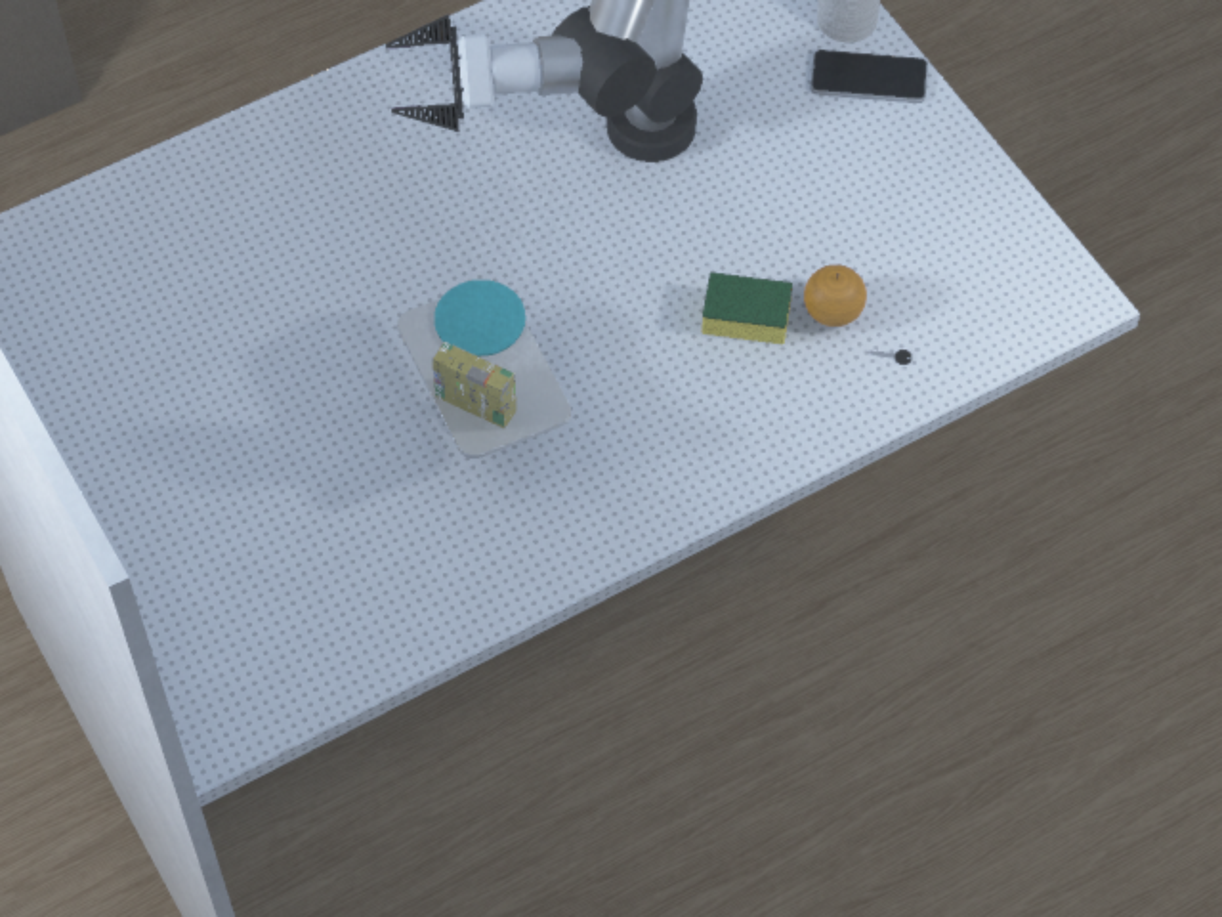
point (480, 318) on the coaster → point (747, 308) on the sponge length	0.31 m
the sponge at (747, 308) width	0.09 m
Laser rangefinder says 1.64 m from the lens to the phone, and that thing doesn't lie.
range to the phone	1.64 m
